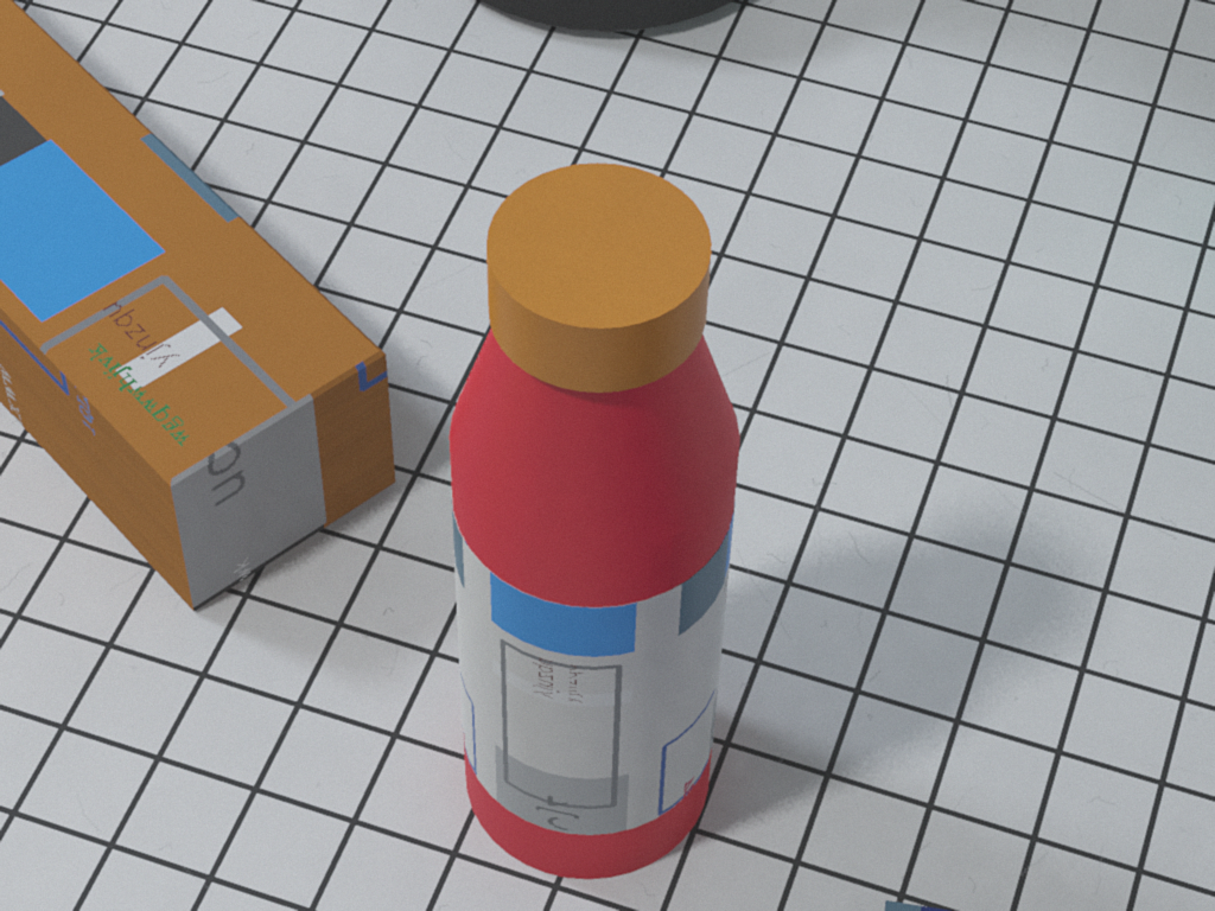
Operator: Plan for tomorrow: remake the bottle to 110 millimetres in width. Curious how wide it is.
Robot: ~41 millimetres
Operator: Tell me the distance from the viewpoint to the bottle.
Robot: ~363 millimetres
